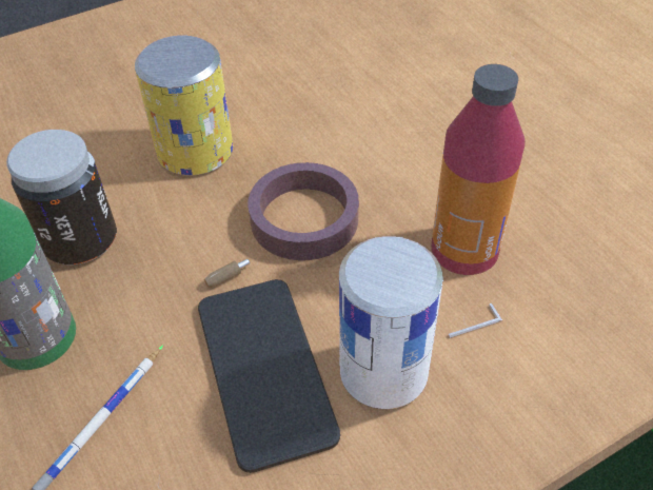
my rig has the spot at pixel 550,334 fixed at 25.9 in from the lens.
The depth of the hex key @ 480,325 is 26.1 in.
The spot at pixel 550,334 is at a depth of 25.9 in.
